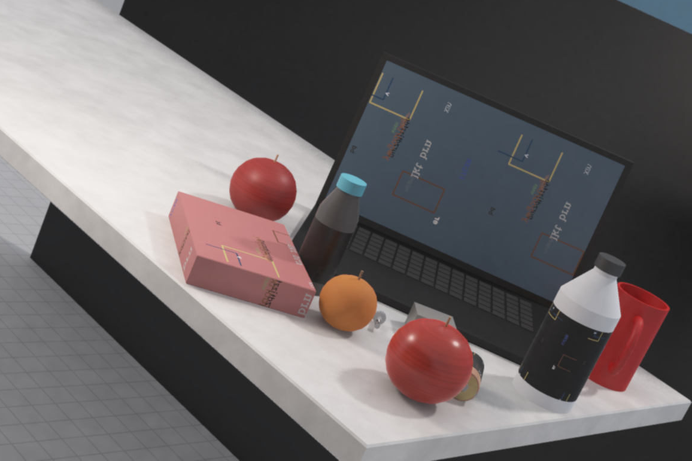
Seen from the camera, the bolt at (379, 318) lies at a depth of 1.32m.
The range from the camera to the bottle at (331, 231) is 1.31m.
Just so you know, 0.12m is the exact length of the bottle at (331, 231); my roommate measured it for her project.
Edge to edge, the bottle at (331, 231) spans 0.04m.
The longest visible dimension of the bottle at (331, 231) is 0.12m.
